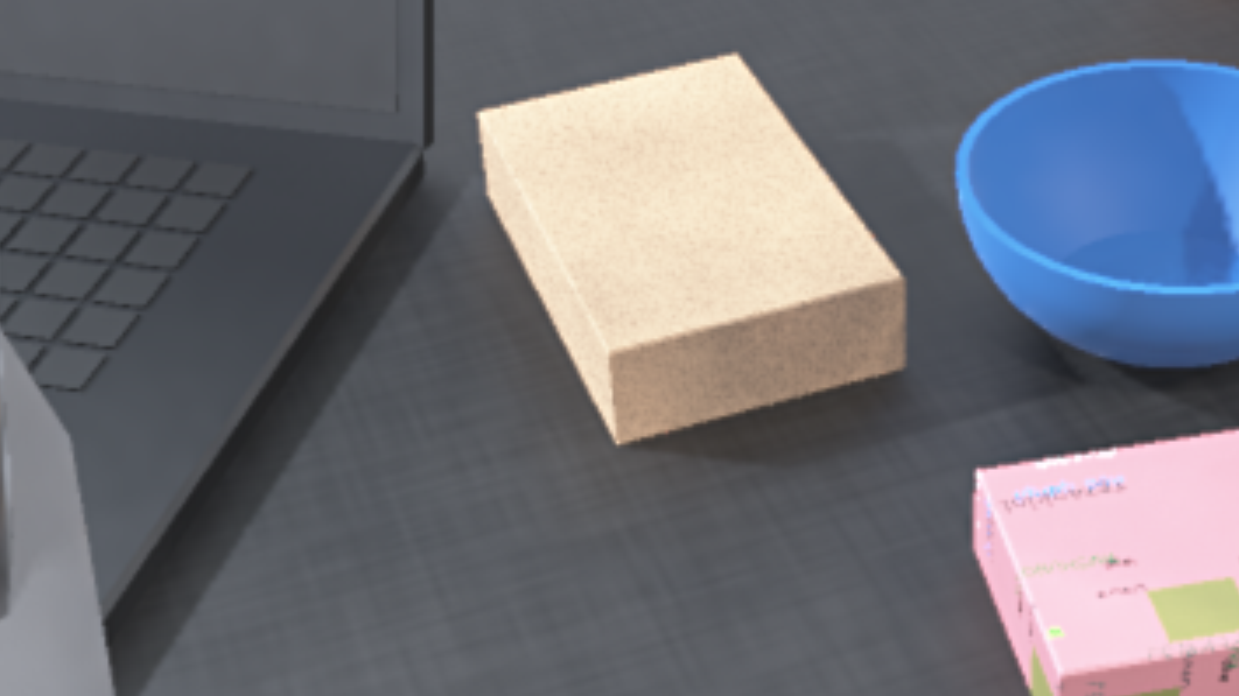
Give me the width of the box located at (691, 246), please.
0.089 m
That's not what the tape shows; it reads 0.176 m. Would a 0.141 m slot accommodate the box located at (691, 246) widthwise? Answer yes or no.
no
